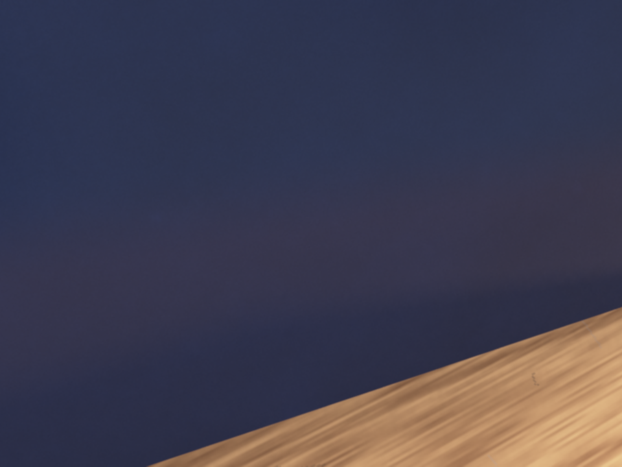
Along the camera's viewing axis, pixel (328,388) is 29 centimetres out.
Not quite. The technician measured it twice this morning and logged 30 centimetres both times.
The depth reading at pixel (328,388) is 30 centimetres.
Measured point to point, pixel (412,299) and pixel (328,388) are 4 centimetres apart.
